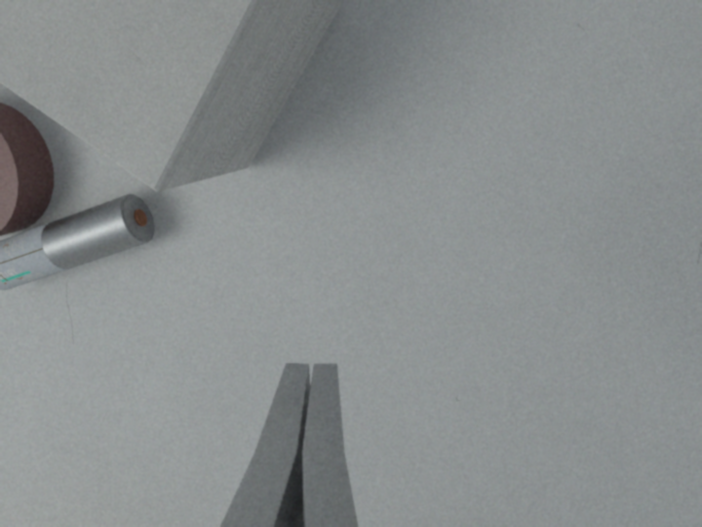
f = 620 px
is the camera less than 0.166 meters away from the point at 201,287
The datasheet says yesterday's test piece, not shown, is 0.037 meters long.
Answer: no
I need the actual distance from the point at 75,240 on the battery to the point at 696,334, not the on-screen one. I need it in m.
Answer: approximately 0.209 meters
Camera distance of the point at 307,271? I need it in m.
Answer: approximately 0.221 meters
